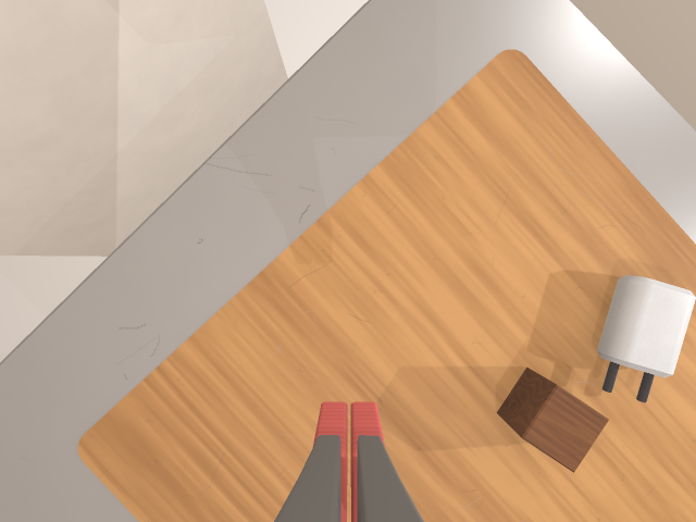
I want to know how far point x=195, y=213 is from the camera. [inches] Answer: 8.1
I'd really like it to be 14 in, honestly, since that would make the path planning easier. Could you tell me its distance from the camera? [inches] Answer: 8.1
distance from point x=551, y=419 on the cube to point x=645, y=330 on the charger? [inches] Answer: 2.6
